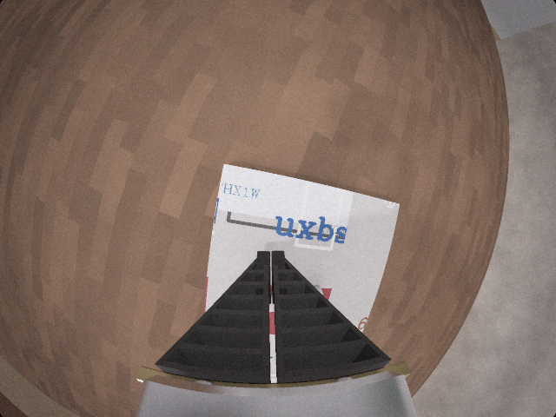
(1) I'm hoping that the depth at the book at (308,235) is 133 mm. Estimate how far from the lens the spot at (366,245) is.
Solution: about 131 mm
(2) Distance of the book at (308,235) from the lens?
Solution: about 121 mm
